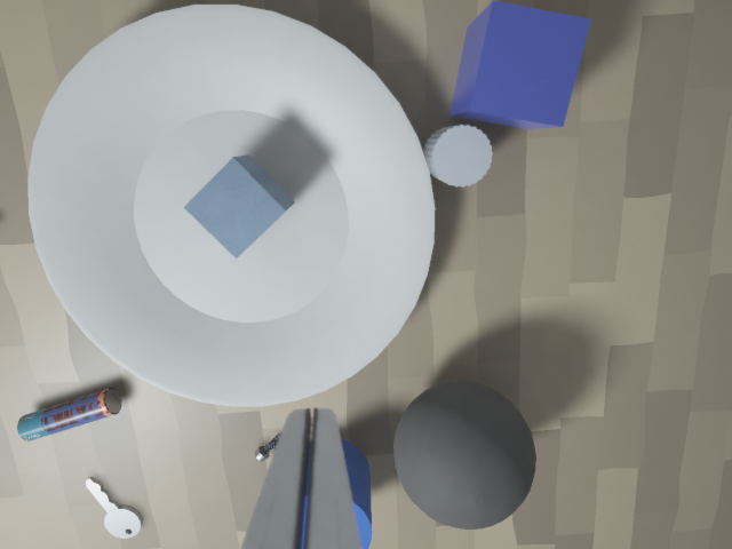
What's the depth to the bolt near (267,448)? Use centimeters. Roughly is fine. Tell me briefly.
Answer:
Depth: 26 centimetres.
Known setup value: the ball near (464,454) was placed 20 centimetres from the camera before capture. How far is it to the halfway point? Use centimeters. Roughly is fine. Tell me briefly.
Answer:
That would be 10 centimetres.
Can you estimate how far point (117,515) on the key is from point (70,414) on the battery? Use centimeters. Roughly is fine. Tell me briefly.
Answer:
I get 7 centimetres.
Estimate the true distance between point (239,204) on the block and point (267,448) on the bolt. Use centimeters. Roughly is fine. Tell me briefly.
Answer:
It comes to 14 centimetres.
